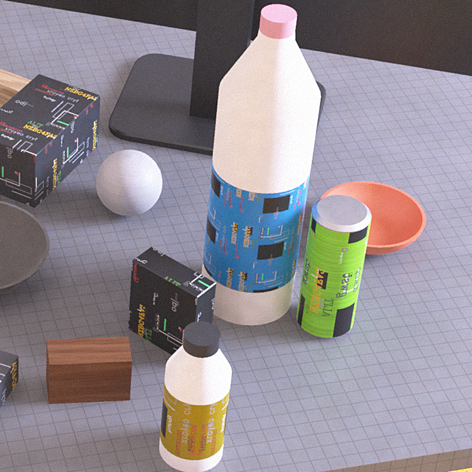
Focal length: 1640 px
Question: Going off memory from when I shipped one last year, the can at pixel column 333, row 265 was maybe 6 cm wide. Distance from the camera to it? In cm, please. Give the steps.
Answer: Physical size ≈ 5.2 cm
Endpoints: (304, 261), (361, 271)
Size in pixels = √((361 - 304)² + (271 - 261)²) = 58 px
Depth = focal length × physical size / size in pixels = 1640 × 5.2 / 58 = 147.0 cm
